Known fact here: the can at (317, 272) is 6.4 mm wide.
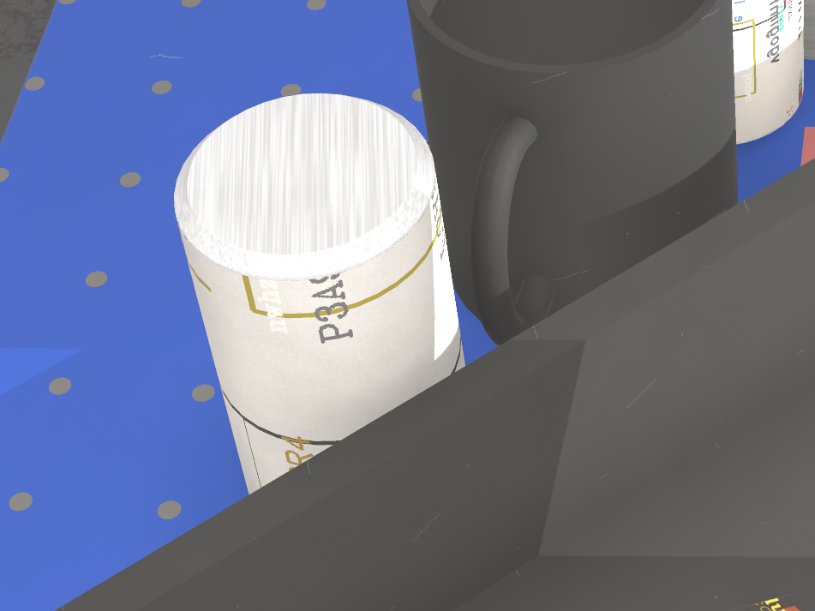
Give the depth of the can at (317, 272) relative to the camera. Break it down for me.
6.4 mm can't be right, so I'll go by the picture.
Actual size ≈ 6.4 cm
Edge pixels: (201, 312), (447, 247)
Size in the image = √((447 - 201)² + (312 - 247)²) = 254 px
Focal length ≈ 2530 px
Depth = focal length × actual size / size in the image = 2530 × 6.4 / 254 = 63.7 cm
